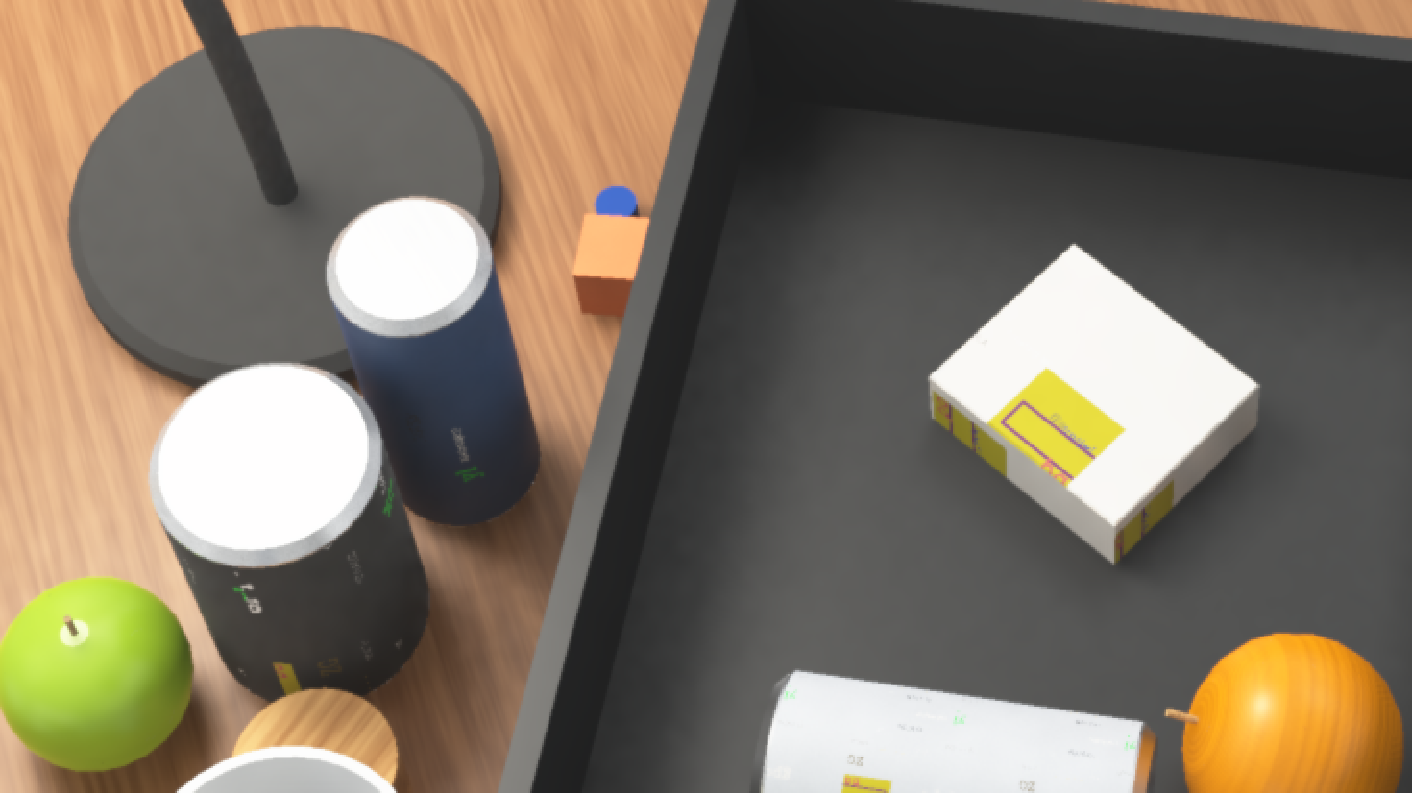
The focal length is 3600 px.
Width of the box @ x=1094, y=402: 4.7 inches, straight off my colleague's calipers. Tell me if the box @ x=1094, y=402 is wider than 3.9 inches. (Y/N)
Y
